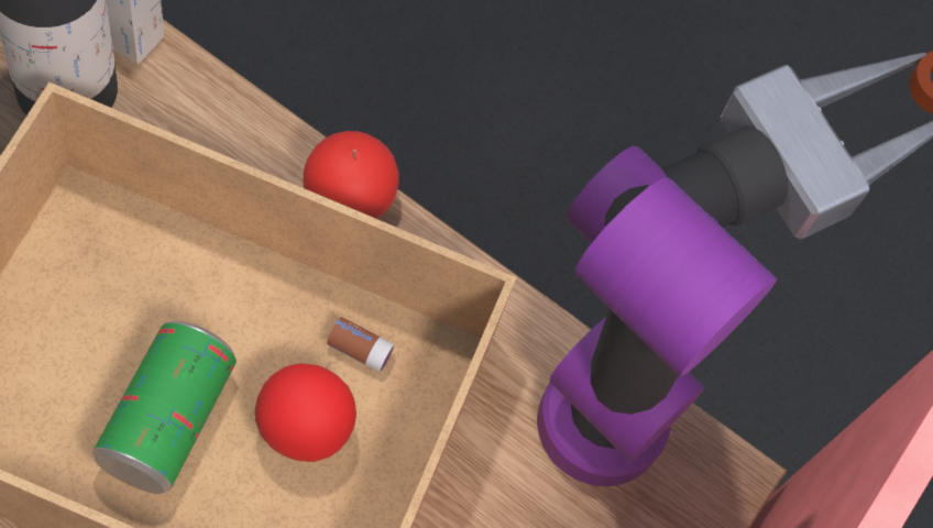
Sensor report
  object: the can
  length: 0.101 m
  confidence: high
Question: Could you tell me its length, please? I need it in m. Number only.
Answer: 0.101

